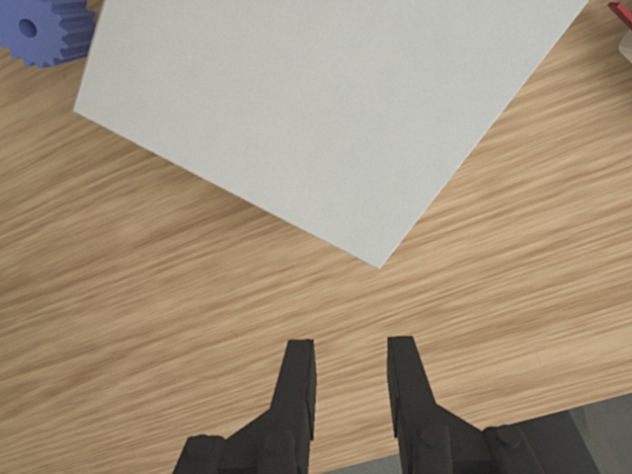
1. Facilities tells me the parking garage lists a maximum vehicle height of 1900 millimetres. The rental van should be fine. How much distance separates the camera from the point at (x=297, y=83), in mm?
124 millimetres
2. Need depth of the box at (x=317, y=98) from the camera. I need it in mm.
126 millimetres
